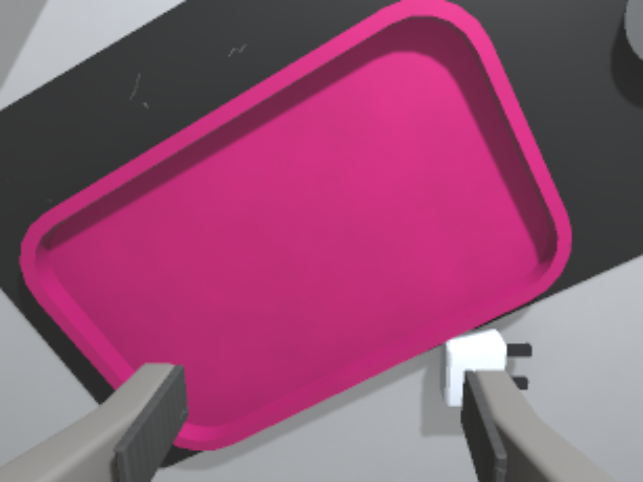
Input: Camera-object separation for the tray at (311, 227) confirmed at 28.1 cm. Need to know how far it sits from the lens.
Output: 28.1 cm
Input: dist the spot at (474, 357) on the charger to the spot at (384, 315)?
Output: 6.4 cm
